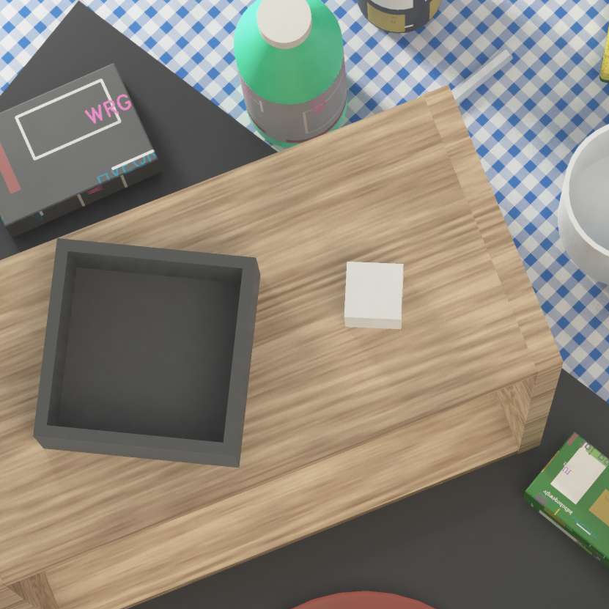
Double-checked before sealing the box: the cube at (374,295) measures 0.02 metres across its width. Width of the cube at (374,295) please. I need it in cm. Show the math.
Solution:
Actual size = 2.0 cm (your figure)
There's nothing to calculate: the width is 2.0 cm.
